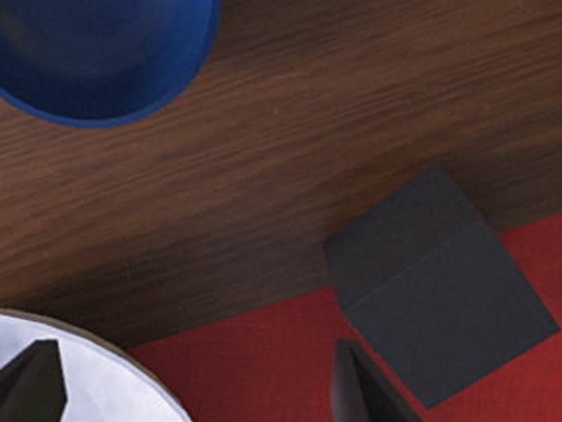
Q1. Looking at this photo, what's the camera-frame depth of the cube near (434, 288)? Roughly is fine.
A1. That's 0.22 meters.

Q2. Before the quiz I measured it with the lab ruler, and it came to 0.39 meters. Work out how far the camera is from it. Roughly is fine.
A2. 0.39 meters.

